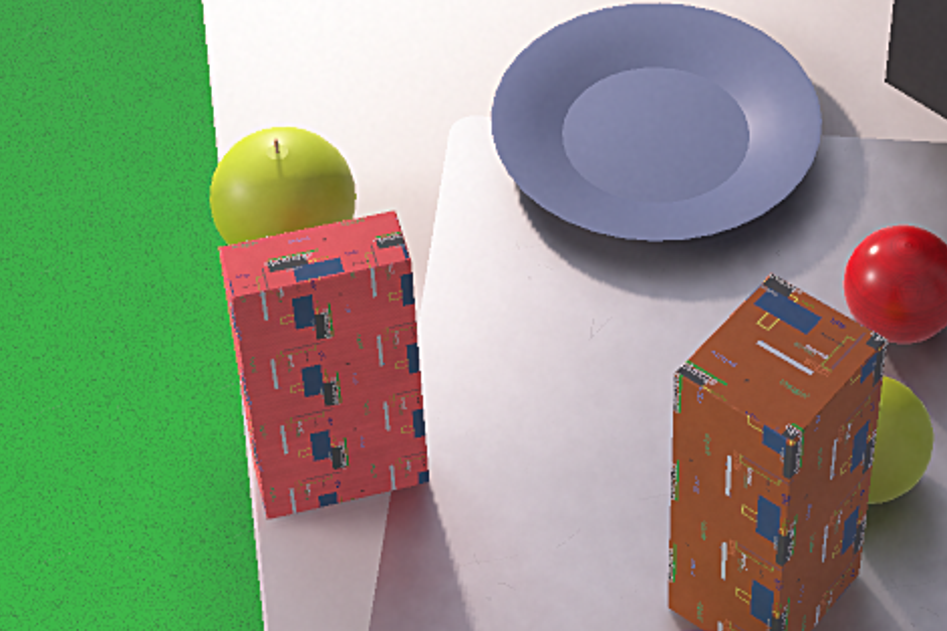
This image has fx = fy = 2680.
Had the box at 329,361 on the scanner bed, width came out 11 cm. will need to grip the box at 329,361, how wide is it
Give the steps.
Actual span ≈ 11.0 cm (as stated)
So the width is 11.0 cm.
